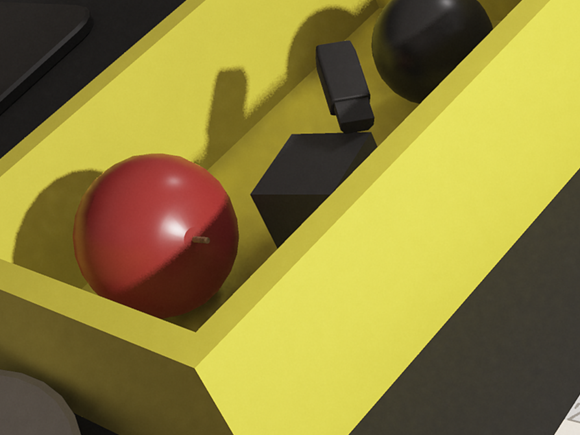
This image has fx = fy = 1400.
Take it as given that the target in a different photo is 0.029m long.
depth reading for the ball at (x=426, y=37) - 0.621m
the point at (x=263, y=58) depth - 0.706m
